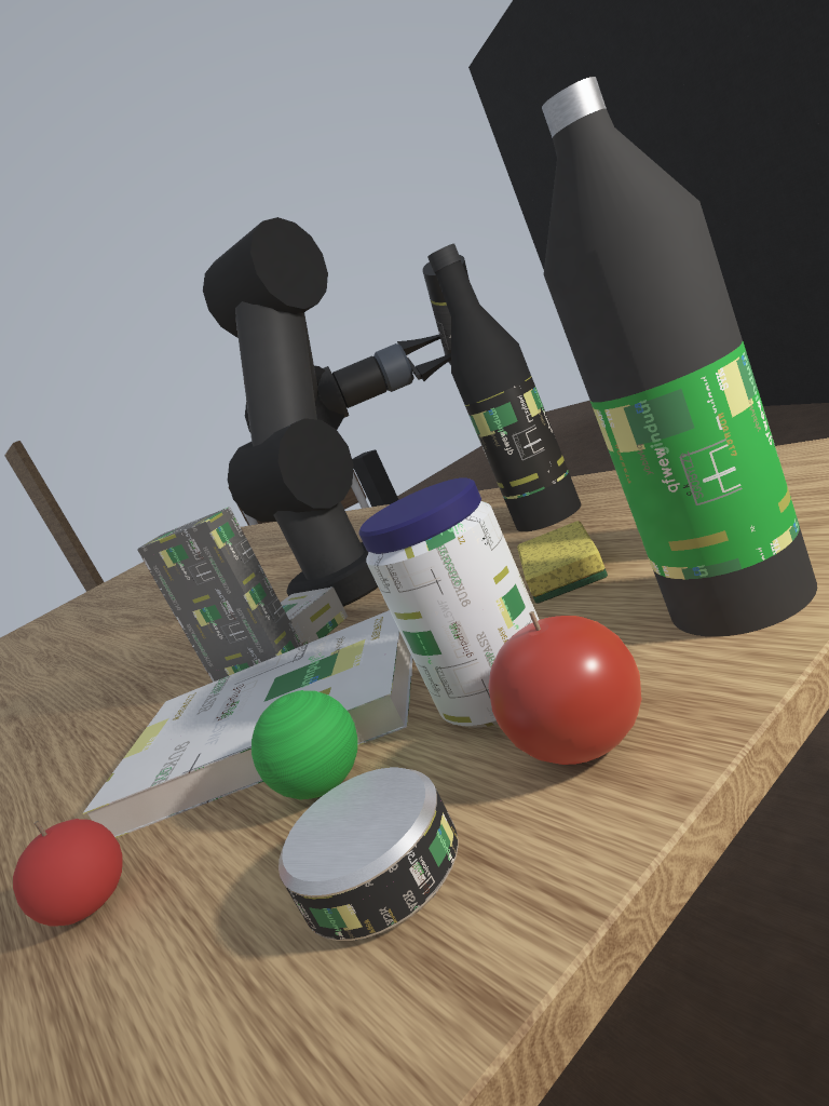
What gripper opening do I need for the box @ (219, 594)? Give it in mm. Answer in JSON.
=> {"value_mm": 96}
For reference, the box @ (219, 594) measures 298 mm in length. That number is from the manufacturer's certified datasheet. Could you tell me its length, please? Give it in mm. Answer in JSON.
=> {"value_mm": 298}
